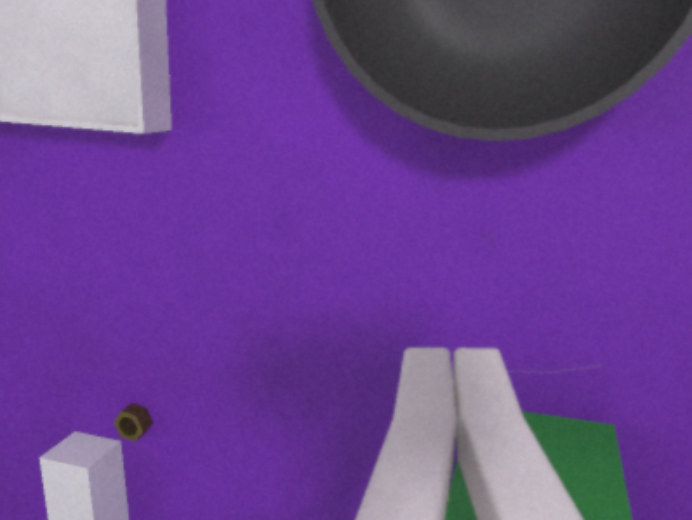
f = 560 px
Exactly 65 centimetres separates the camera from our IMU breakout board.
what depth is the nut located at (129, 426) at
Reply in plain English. The camera is 25.7 centimetres from the nut located at (129, 426).
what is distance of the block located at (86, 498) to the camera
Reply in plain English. Maybe 25.4 centimetres.
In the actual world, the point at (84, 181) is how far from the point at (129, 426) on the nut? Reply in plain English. I'd say 10.6 centimetres.
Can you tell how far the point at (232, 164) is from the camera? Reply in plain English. Roughly 20.6 centimetres from the viewpoint.
